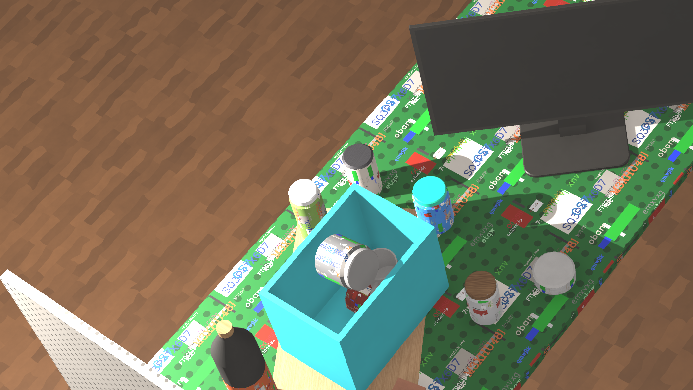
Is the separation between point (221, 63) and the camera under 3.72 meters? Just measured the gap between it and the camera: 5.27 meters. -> nope
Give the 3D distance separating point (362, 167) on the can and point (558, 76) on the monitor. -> 0.44 meters
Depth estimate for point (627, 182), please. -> 3.67 meters
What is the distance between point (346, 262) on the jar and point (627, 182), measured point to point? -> 0.66 meters
